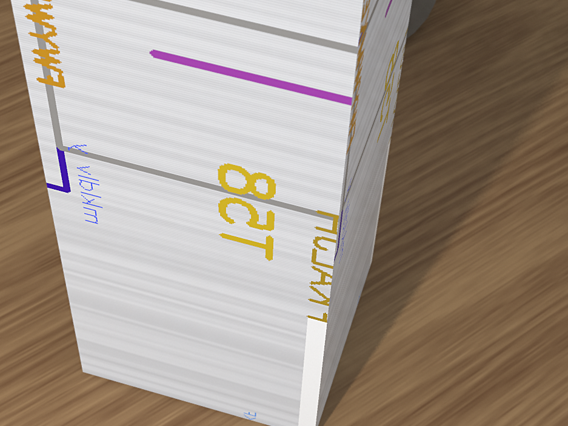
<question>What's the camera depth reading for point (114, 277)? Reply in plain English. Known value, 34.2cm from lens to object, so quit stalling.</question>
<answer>Measured from the camera, point (114, 277) is 34.2cm away.</answer>
